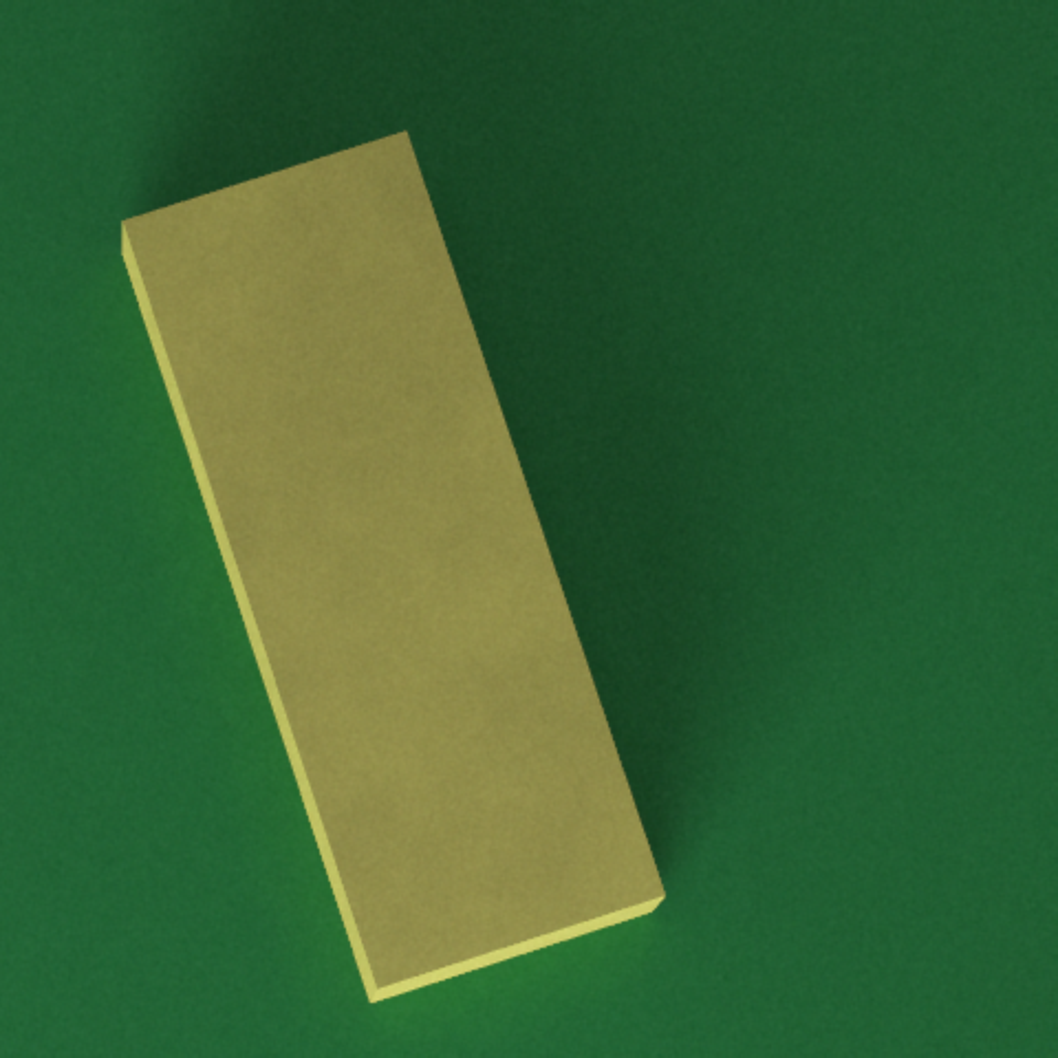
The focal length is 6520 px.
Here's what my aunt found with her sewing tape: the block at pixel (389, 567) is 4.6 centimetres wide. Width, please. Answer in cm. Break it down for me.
Physical size = 4.6 cm (given)
There's nothing to calculate: the width is 4.6 cm.
